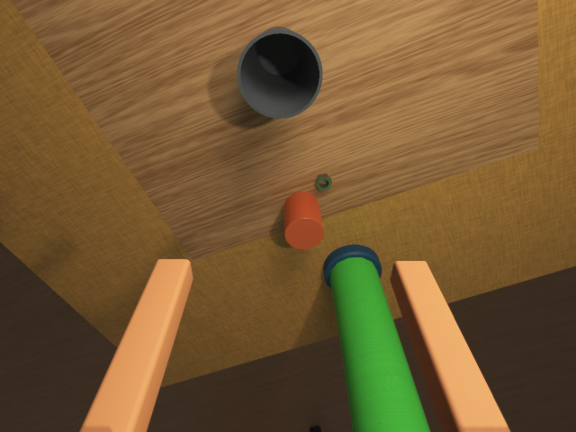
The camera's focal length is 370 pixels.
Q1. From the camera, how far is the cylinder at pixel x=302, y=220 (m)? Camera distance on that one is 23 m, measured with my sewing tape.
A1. It looks closer to 0.465 m, so I'd double-check that 23 m.

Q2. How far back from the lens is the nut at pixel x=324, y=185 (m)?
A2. 0.507 m

